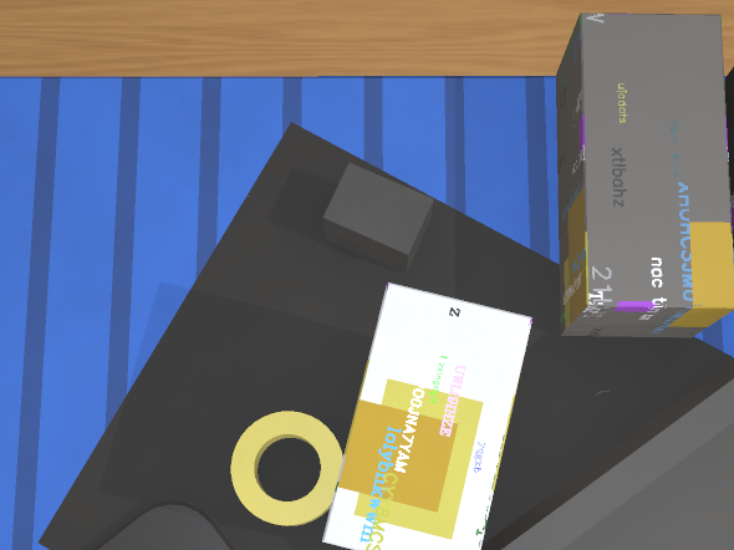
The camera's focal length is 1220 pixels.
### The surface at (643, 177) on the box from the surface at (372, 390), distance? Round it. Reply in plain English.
Somewhere around 18 centimeters.

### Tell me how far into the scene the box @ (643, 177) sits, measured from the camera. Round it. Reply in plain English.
Roughly 55 centimeters.

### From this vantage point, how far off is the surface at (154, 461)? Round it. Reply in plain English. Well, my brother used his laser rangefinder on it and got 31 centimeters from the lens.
It's 31 centimeters.

